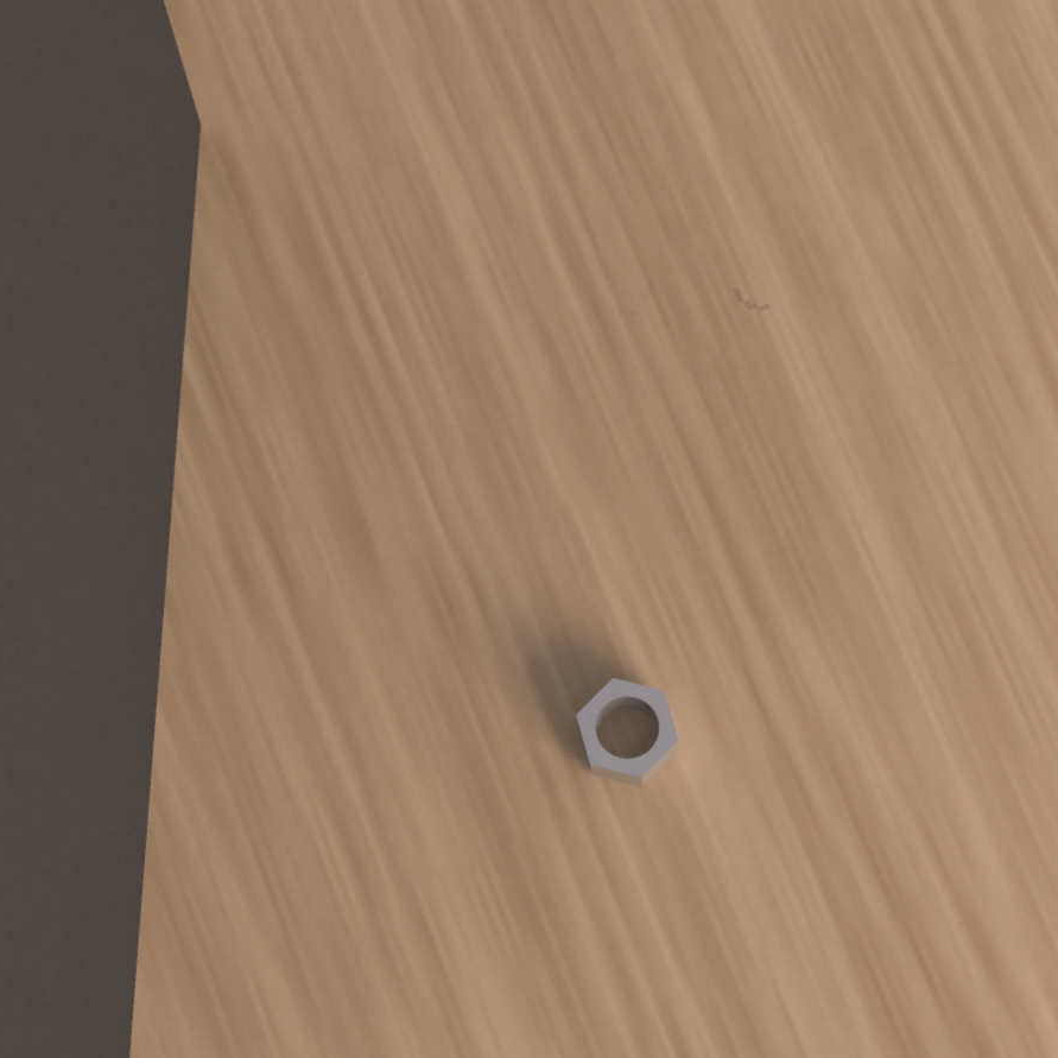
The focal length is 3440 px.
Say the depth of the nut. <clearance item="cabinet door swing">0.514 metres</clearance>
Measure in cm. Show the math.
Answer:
Physical span ≈ 1.3 cm
Endpoints: (582, 745), (672, 719)
Apparent span = √((672 − 582)² + (745 − 719)²) = 94 px
Depth = focal length × physical span / apparent span = 3440 × 1.3 / 94 = 47.6 cm
